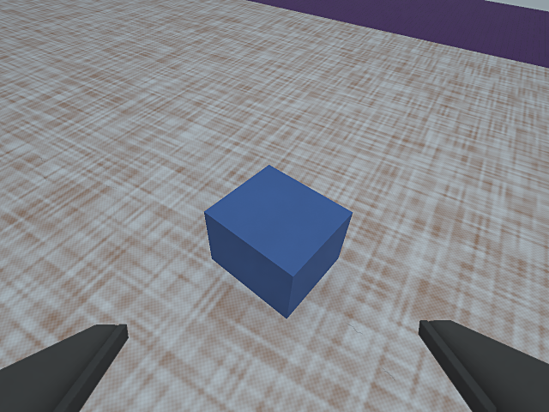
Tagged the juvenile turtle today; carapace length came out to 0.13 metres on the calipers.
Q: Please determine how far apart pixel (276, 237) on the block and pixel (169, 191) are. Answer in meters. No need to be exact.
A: ~0.13 metres.
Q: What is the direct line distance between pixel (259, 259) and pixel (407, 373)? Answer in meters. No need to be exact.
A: ~0.1 metres.
